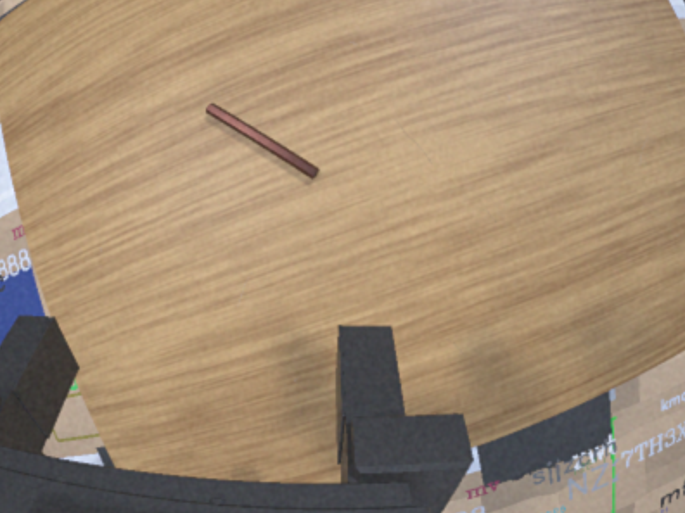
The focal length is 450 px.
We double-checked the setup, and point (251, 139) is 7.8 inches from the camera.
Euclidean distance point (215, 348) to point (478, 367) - 5.1 inches
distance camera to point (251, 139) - 7.8 inches
